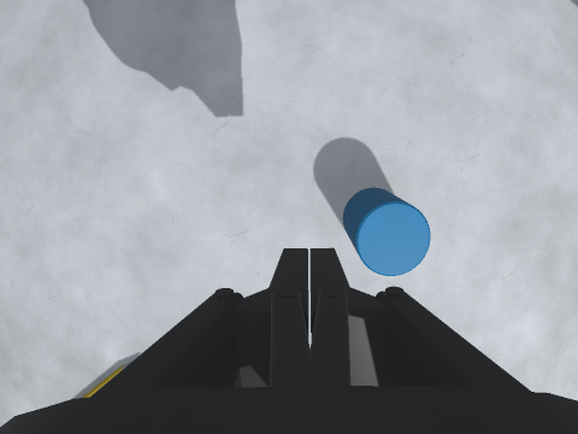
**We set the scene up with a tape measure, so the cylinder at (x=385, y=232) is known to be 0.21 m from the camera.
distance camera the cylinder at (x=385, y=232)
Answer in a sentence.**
The cylinder at (x=385, y=232) is at a depth of 0.21 m.

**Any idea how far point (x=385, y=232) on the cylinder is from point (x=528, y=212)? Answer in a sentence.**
The distance from point (x=385, y=232) on the cylinder to point (x=528, y=212) is 0.151 m.

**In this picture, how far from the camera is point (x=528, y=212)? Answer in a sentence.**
The distance between the lens and point (x=528, y=212) is 0.271 m.

